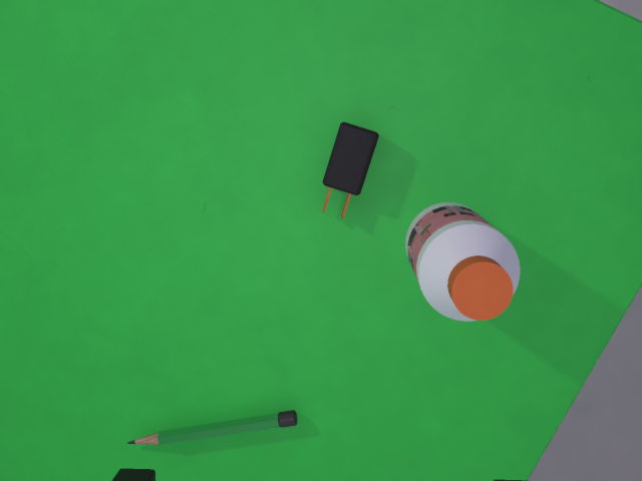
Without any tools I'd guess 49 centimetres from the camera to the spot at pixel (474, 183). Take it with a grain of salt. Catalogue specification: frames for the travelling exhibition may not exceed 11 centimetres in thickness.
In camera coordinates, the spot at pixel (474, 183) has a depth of 42 centimetres.
